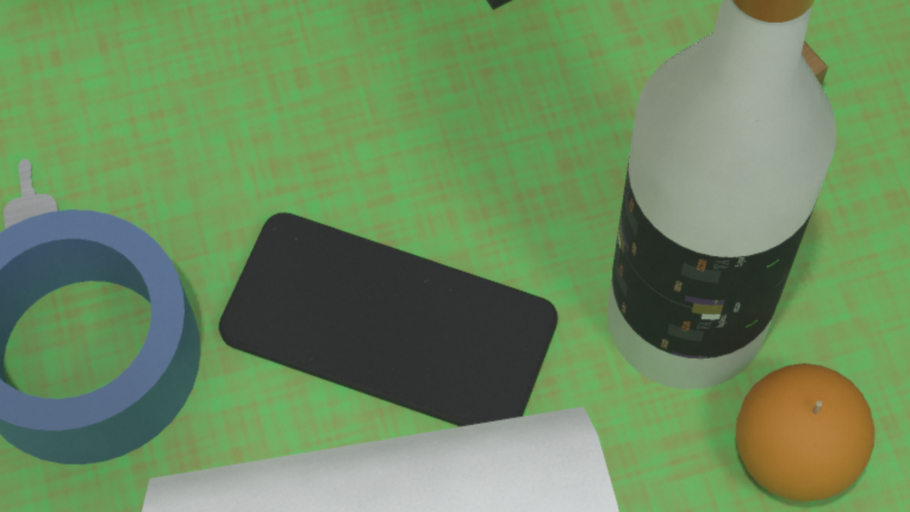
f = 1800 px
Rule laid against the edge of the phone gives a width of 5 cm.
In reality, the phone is 5 cm wide.
